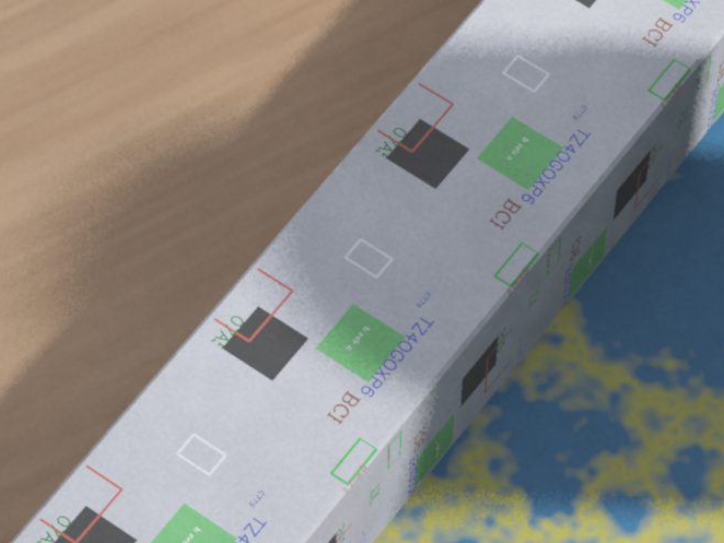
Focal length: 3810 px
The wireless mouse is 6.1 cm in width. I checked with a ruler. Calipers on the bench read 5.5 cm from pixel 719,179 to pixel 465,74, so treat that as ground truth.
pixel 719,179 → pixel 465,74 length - 5.5 cm.
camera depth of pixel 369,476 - 60.5 cm.
